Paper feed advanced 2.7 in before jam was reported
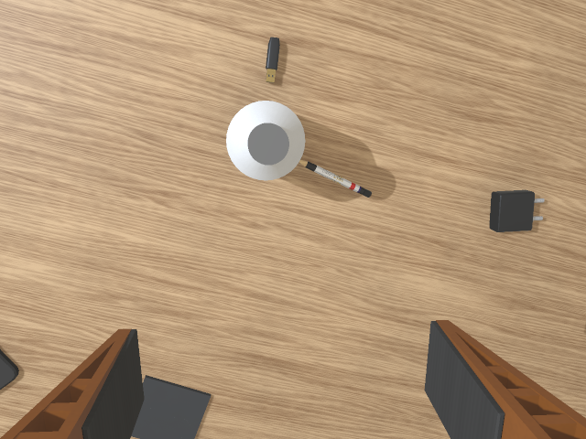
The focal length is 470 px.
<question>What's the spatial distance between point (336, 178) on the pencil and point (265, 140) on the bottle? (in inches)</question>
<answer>6 in</answer>
